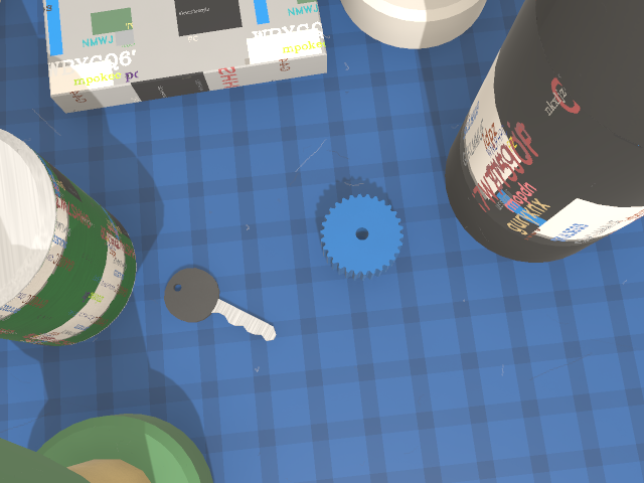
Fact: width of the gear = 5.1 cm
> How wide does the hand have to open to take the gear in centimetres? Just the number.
5.1
